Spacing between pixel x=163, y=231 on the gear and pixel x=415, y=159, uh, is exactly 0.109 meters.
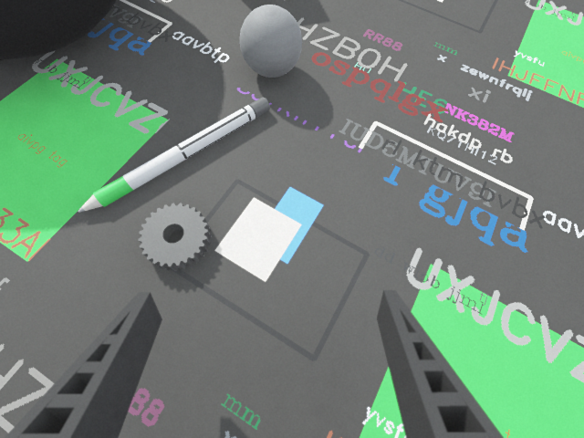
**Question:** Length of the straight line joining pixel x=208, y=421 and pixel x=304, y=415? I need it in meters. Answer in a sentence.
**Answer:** The vector from pixel x=208, y=421 to pixel x=304, y=415 has a length of 0.029 meters.

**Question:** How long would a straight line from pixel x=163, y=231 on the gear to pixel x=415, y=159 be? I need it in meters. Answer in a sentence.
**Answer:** Between pixel x=163, y=231 on the gear and pixel x=415, y=159, the distance is 0.109 meters.

